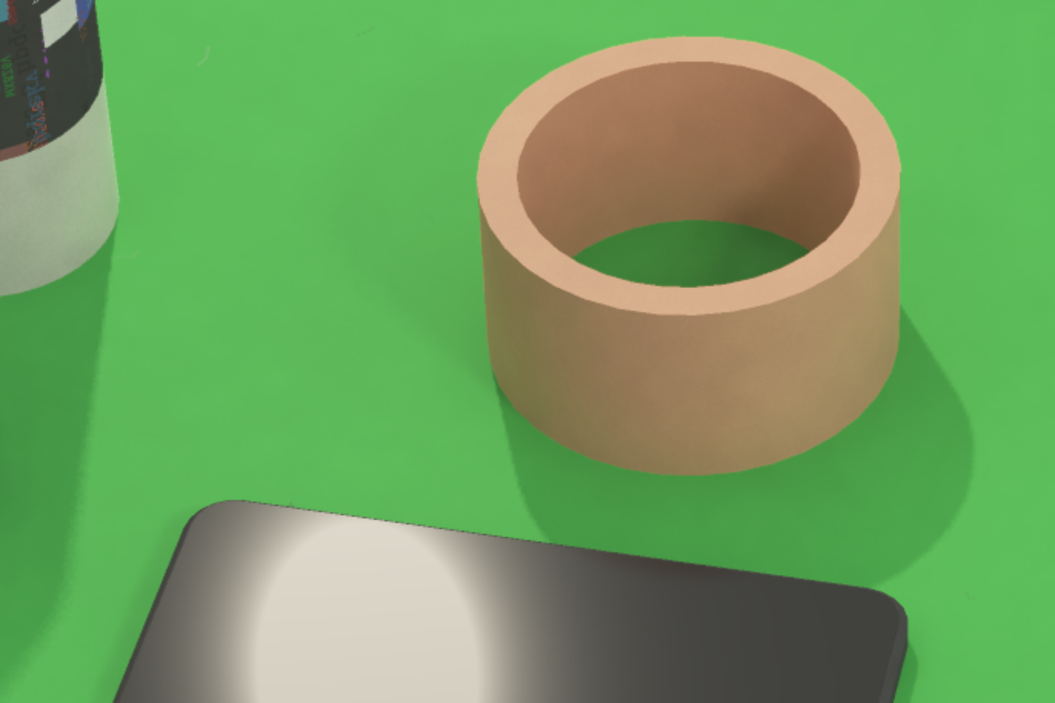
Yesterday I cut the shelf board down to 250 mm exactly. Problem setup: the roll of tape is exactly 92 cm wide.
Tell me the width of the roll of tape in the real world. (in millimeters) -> I think there's been a mix-up: it looks like 92 mm, not 92 cm.
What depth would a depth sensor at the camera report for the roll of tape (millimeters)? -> Looks like 1133 mm.
